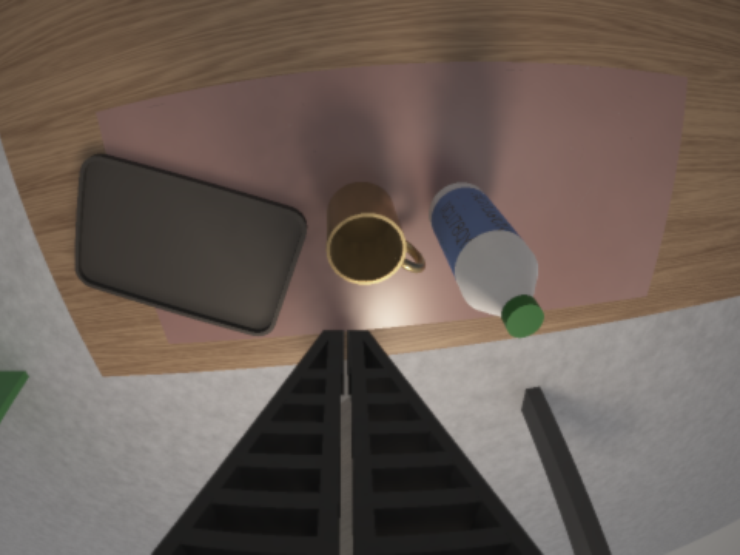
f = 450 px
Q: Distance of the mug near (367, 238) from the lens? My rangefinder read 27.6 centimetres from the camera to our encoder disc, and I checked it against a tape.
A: ~48.3 centimetres.
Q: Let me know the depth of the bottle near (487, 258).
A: ~34.1 centimetres.
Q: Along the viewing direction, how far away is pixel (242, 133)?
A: ~41.5 centimetres.
